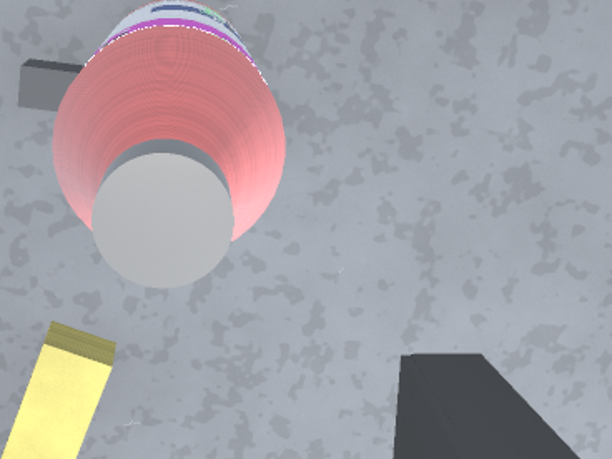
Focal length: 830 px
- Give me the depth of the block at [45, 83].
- Depth: 33.7 cm.
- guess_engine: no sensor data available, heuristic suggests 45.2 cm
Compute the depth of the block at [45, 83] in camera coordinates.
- Maybe 33.7 cm.
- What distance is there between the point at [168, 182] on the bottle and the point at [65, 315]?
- 24.8 cm
